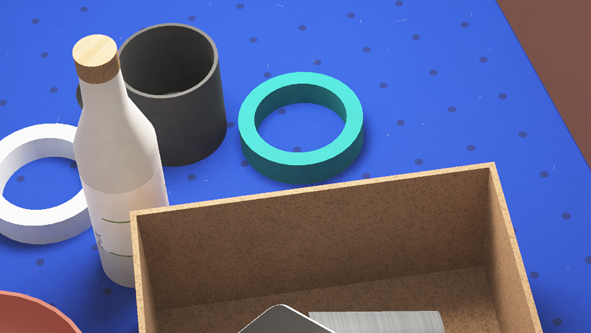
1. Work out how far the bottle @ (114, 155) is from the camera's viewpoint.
1.078 metres
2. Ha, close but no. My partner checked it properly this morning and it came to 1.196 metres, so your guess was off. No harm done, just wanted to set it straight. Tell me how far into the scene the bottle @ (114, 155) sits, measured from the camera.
1.196 metres
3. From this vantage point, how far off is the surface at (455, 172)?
1.213 metres
